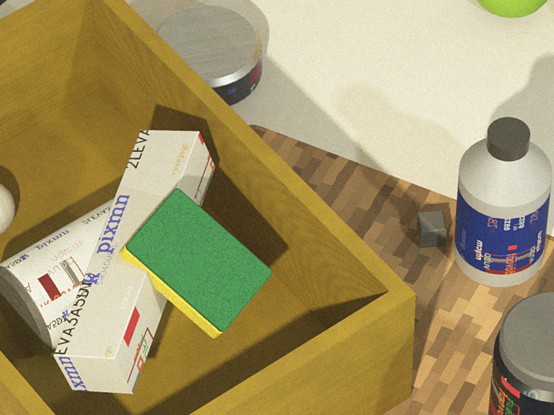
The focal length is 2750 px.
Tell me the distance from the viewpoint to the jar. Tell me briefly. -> Estimated at 1.77m.
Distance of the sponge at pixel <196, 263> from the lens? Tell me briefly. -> I'd say 1.85m.
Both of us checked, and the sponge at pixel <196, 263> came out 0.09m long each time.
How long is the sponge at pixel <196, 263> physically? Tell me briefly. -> The stated value is 0.09m.
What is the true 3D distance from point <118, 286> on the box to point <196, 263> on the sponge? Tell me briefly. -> It comes to 0.06m.
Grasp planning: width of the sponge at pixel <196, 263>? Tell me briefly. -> 0.06m wide.
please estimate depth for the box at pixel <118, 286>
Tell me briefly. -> The camera is 1.88m from the box at pixel <118, 286>.
